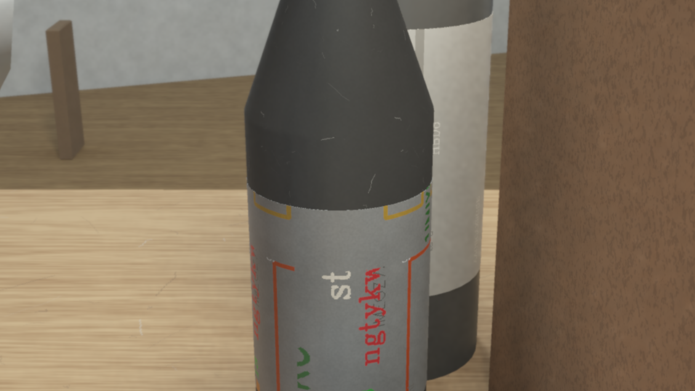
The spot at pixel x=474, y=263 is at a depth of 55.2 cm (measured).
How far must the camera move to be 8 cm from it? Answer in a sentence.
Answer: It works out to 47.2 cm.
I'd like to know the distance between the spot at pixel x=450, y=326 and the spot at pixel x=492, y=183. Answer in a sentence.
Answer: A straight line from the spot at pixel x=450, y=326 to the spot at pixel x=492, y=183 would be 317 cm long.
